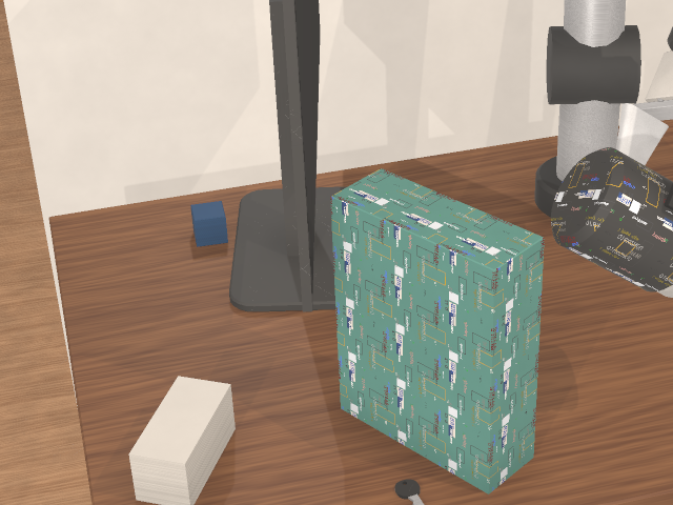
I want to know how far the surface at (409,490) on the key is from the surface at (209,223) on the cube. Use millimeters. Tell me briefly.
Close to 423 mm.
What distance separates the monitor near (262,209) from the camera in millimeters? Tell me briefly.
1452 mm or so.
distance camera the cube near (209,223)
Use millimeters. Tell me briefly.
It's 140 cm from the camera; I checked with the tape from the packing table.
Depth: 1400 mm.
